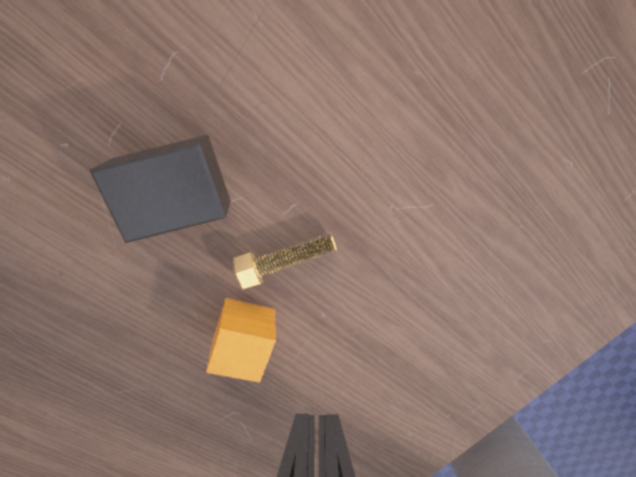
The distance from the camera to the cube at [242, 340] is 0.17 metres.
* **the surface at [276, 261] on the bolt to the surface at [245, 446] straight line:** 0.14 metres
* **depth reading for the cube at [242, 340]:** 0.17 metres
